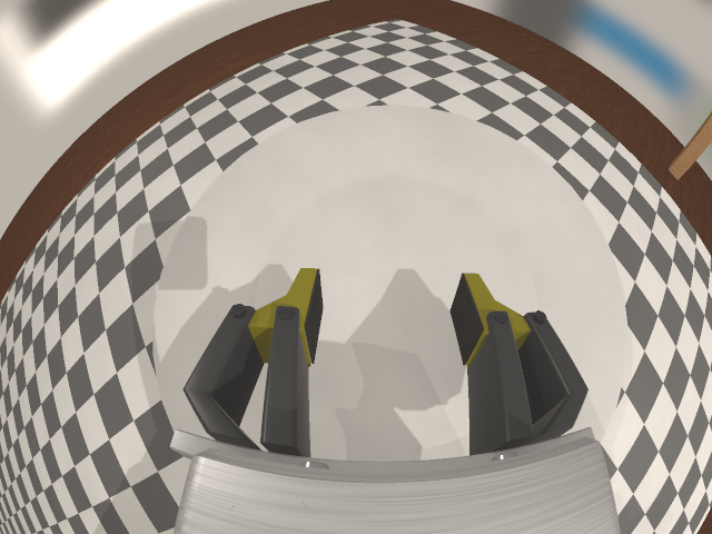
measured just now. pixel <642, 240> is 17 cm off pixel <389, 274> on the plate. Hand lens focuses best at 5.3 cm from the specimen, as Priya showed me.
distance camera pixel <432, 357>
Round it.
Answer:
10 cm
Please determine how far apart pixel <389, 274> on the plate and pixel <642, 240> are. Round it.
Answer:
17 cm
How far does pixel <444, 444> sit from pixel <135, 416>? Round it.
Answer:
14 cm
